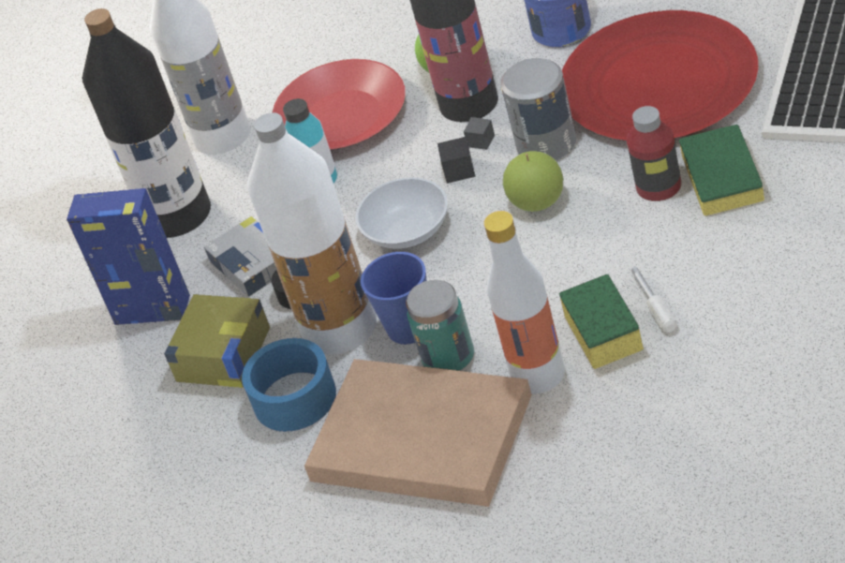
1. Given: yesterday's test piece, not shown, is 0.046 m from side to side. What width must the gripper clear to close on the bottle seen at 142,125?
About 0.09 m across.
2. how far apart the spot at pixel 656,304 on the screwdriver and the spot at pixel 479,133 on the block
0.37 m or so.
